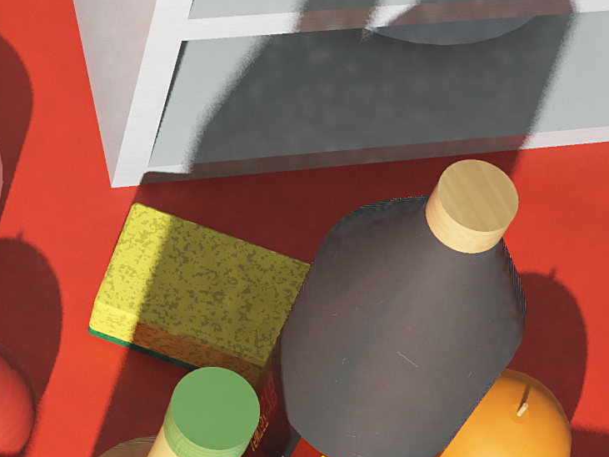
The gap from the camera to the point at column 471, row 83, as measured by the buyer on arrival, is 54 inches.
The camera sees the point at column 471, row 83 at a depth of 54 inches.
